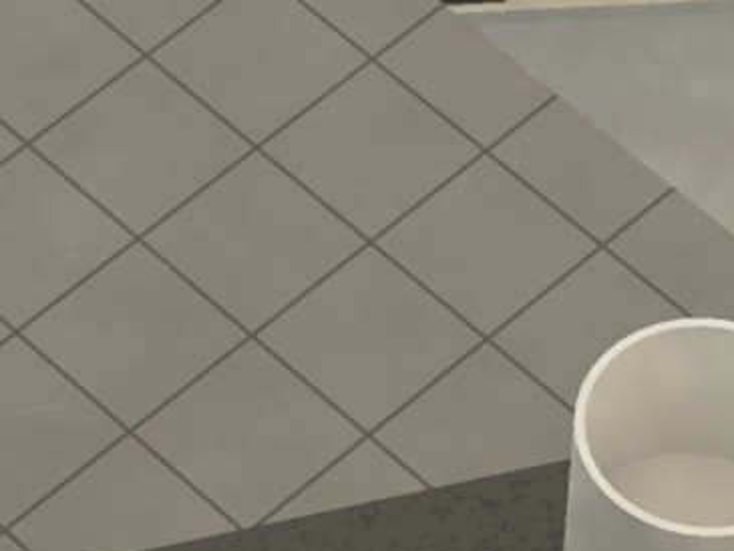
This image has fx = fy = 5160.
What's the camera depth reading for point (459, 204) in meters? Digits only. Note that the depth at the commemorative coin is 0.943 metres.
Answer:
1.78
